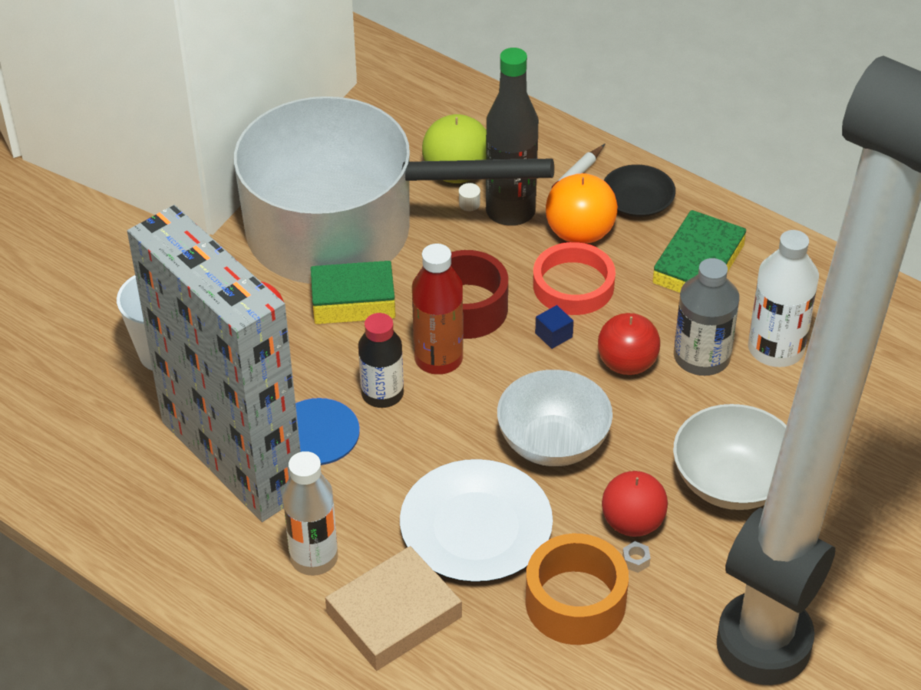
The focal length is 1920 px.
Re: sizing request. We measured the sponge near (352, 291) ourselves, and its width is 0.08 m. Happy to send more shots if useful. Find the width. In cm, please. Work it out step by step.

Actual span = 8.0 cm, as given
There's nothing to calculate: the width is 8.0 cm.
